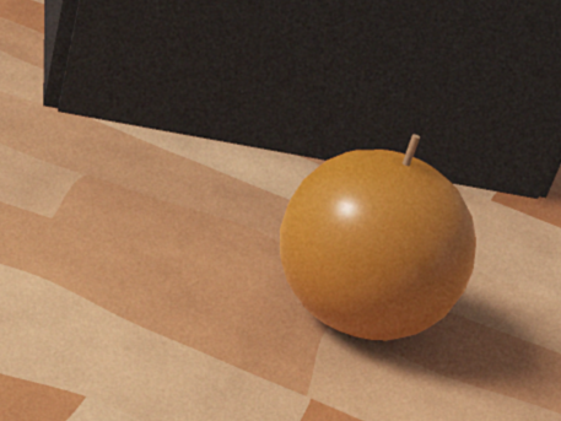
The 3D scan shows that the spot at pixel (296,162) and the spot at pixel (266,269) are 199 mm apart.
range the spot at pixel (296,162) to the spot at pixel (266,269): 199 mm
